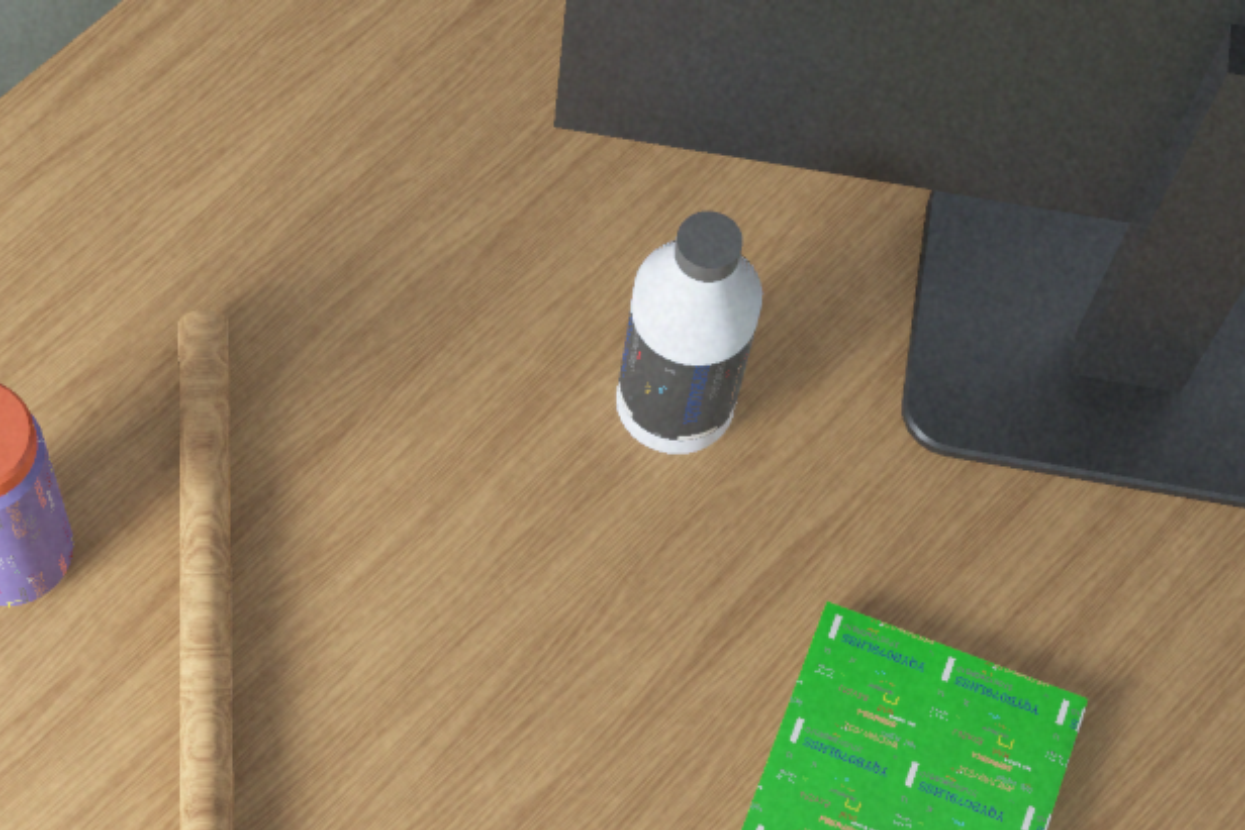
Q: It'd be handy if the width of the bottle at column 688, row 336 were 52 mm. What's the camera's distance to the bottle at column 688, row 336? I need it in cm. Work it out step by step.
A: Actual span ~ 5.9 cm
Edges: (628, 316), (750, 347)
Span in the image = sqrt((750 - 628)**2 + (347 - 316)**2) = 126 px
Focal length ~ 2540 px
Distance = focal length * actual span / span in the image = 2540 * 5.9 / 126 = 118.9 cm
